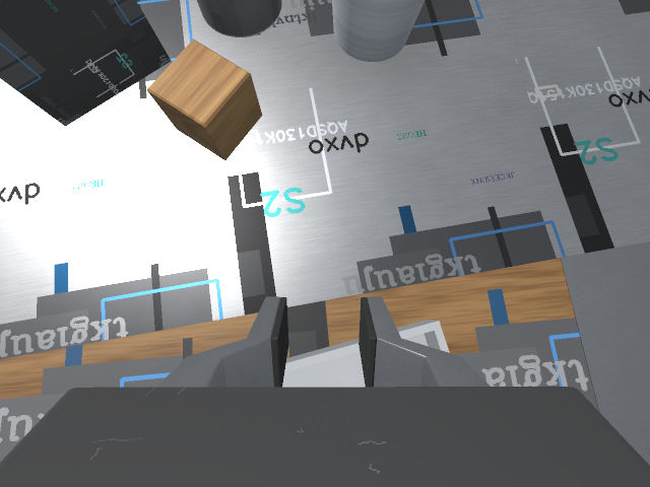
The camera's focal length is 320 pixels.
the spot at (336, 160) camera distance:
7.6 inches
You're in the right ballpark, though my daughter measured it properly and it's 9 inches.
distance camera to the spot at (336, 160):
9 inches
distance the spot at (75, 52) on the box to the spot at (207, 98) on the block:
3.6 inches
